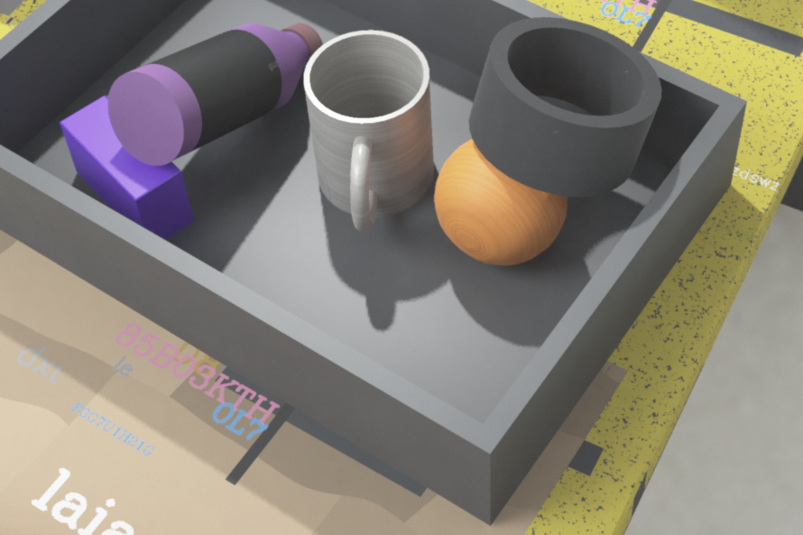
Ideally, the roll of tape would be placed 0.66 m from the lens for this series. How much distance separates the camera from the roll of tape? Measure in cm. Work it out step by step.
Real size ≈ 9.2 cm
Endpoints: (480, 79), (646, 134)
Apparent size = √((646 - 480)² + (134 - 79)²) = 175 px
Focal length ≈ 1520 px
Depth = focal length · real size / apparent size = 1520 · 9.2 / 175 = 79.9 cm
